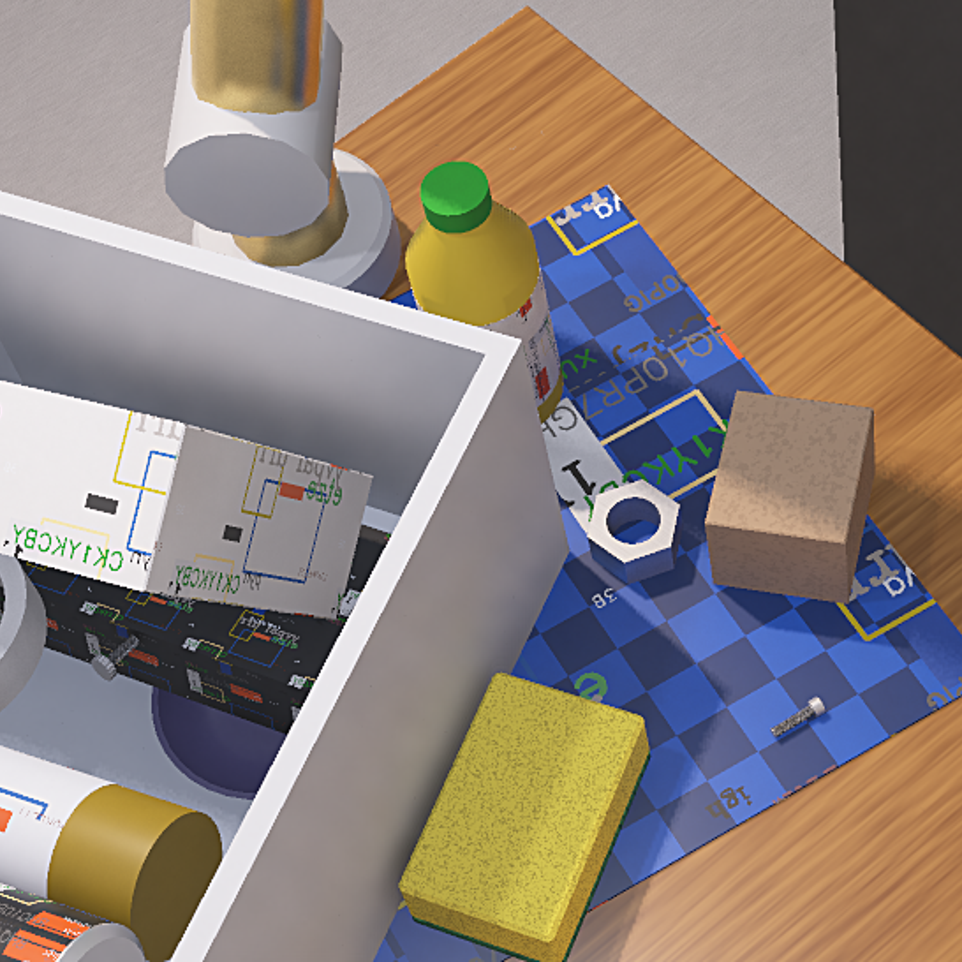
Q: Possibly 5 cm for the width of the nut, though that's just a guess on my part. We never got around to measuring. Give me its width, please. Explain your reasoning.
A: Distance from the camera ≈ 113.4 cm
Opposite edges: (590, 547), (680, 516)
Size in the image = √((680 - 590)² + (547 - 516)²) = 95 px
Focal length ≈ 2500 px
Physical size = distance from the camera × size in the image / focal length = 113.4 × 95 / 2500 = 4.3 cm
